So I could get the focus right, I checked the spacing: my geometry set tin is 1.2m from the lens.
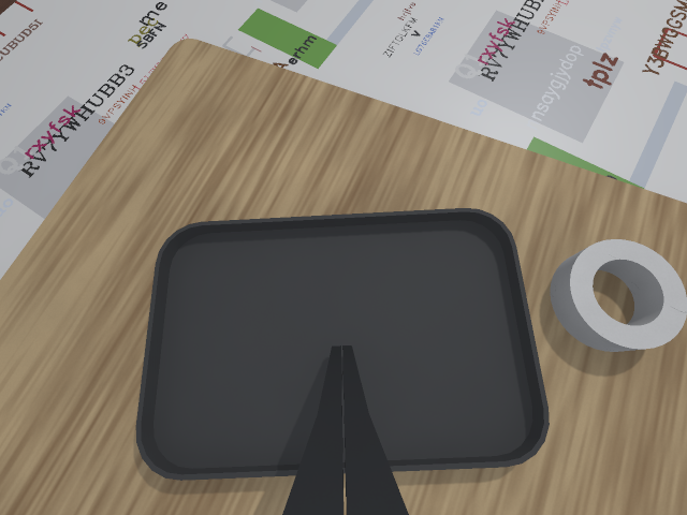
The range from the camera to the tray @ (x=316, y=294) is 0.195m.
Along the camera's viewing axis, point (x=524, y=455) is 0.159m out.
